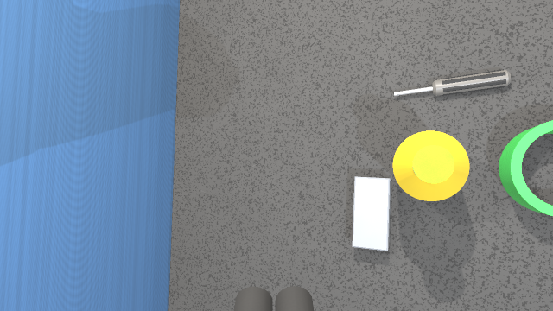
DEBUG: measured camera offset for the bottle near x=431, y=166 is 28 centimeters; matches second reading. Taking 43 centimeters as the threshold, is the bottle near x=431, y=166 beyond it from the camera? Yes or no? No
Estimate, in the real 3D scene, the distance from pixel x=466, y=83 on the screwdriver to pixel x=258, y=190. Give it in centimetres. 29 centimeters
